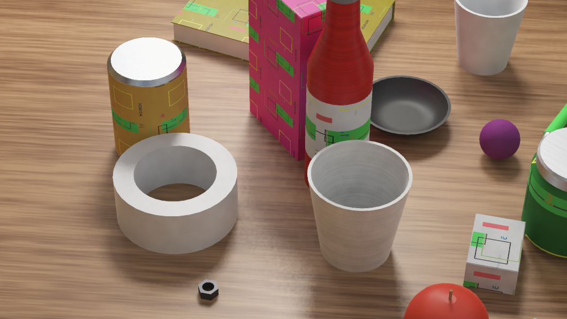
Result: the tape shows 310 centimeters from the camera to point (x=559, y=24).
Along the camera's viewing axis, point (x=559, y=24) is 310 centimeters out.
